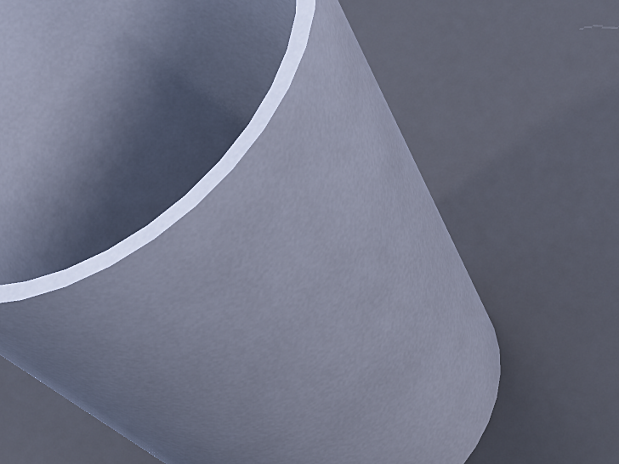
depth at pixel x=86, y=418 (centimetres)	39.1
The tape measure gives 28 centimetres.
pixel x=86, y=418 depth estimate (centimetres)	28
